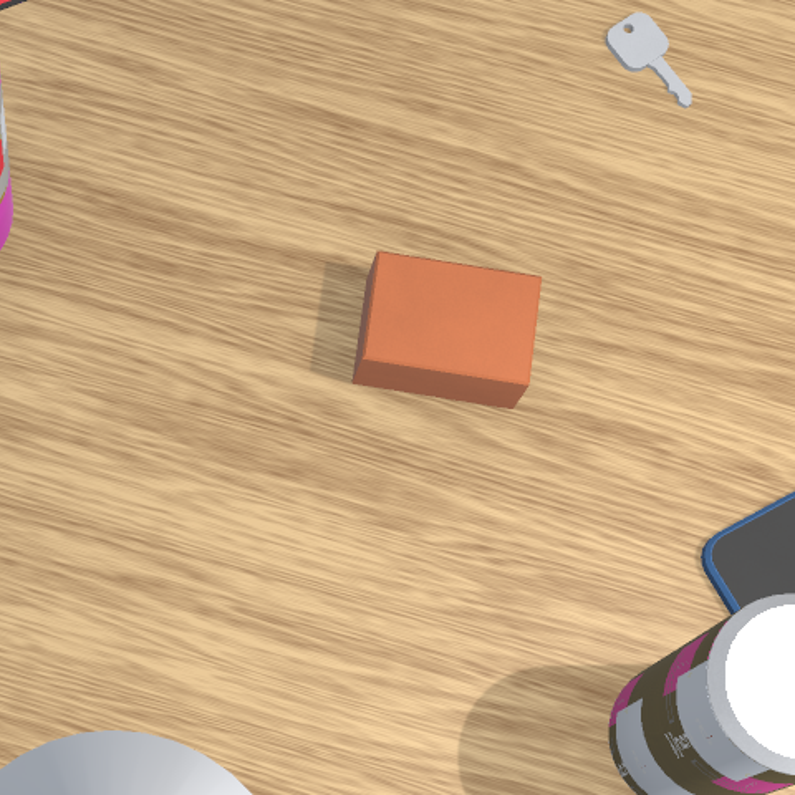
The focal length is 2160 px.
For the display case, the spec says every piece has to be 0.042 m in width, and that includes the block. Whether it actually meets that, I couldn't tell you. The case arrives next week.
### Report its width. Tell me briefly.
Looks like 0.061 m.

